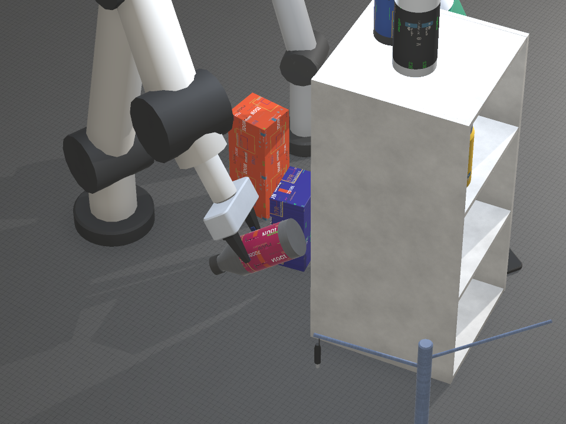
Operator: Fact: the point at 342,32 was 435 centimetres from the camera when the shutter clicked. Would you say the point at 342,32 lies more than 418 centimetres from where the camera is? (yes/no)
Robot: yes
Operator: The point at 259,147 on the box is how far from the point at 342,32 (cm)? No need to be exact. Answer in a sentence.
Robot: Measured point to point, the point at 259,147 on the box and the point at 342,32 are 65 centimetres apart.
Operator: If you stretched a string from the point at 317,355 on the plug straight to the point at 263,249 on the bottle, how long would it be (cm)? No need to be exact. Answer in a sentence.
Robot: Measured point to point, the point at 317,355 on the plug and the point at 263,249 on the bottle are 26 centimetres apart.
